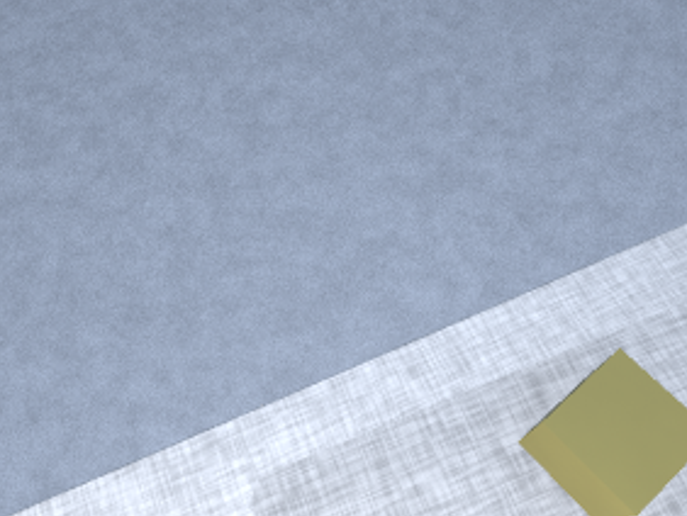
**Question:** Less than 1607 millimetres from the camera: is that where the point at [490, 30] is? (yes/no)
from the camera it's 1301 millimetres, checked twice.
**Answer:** Yes

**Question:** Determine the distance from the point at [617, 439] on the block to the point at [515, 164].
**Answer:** ~994 millimetres

